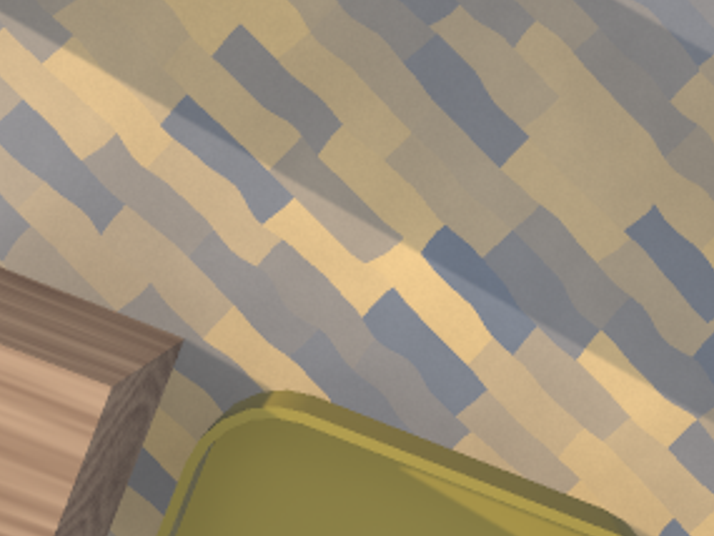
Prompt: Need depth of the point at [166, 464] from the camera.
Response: 0.223 meters

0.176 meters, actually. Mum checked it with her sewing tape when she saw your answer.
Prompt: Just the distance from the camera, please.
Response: 0.176 meters

